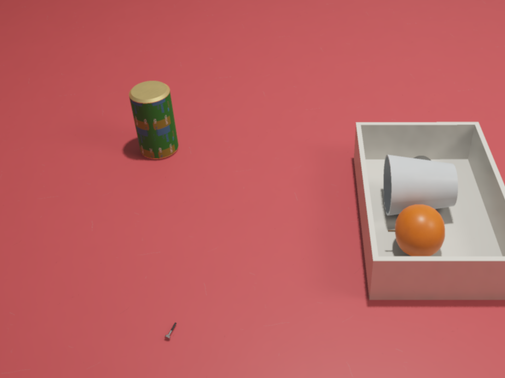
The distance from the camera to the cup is 0.858 meters.
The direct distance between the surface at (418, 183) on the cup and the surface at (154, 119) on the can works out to 0.434 meters.
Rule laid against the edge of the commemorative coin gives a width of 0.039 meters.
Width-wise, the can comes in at 0.064 meters.
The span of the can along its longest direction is 0.133 meters.
